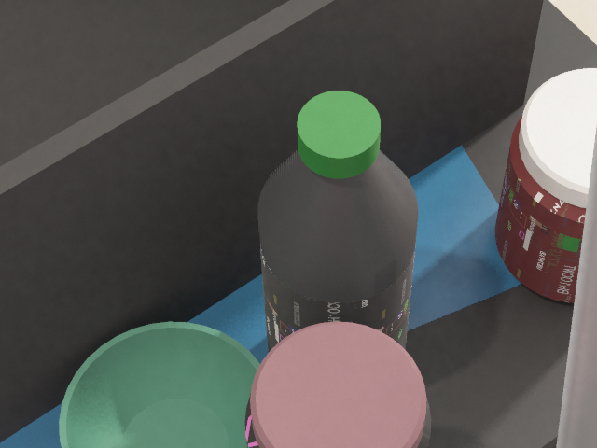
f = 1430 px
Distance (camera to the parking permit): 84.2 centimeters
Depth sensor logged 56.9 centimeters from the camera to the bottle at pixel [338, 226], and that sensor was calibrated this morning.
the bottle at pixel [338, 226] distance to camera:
56.9 centimeters
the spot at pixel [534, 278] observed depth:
71.9 centimeters
